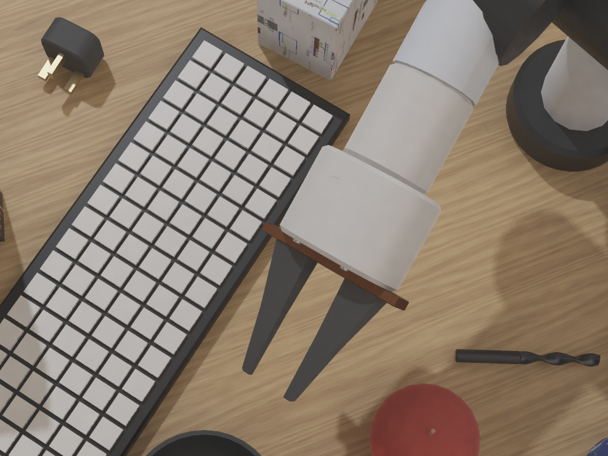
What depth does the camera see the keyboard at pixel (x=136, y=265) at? 800 millimeters.
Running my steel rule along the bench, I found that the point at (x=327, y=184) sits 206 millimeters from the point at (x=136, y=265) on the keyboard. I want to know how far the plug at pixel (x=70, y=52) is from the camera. 818 millimeters.
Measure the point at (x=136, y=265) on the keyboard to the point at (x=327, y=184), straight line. 206 millimeters.
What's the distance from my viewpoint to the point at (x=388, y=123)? 641 millimeters.
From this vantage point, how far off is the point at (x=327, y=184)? 647 millimeters.
